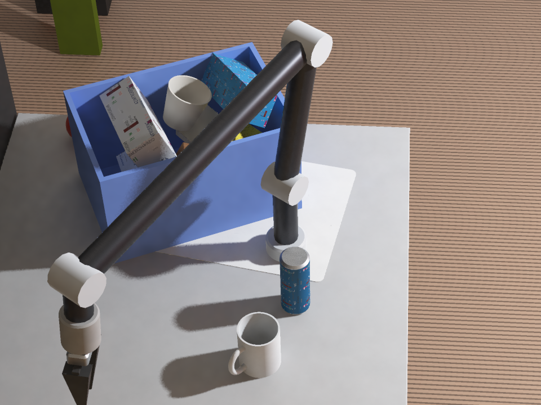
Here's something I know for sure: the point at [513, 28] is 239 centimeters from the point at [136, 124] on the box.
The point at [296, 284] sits 287 centimeters from the camera.
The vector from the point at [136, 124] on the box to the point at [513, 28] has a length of 239 centimeters.
